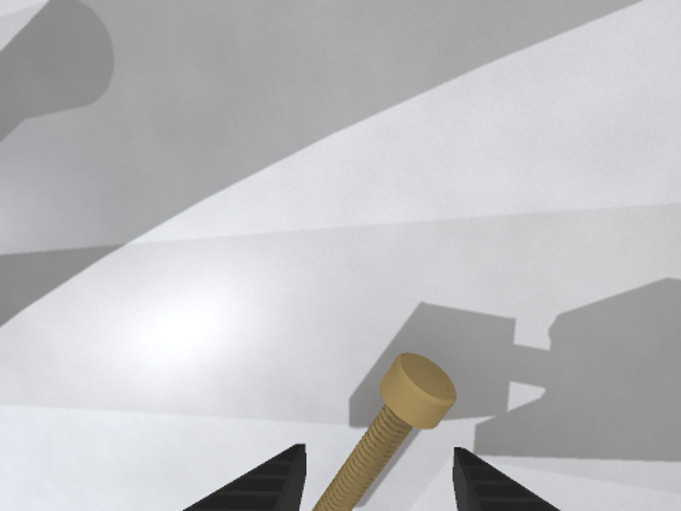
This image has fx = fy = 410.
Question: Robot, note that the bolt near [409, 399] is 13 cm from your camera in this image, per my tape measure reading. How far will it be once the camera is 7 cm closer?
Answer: 6 cm

